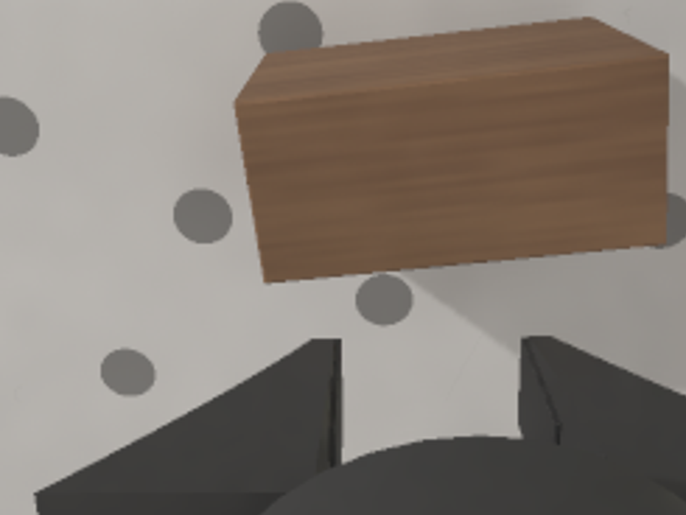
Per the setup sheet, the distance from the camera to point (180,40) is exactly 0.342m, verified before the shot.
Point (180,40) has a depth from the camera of 0.342m.
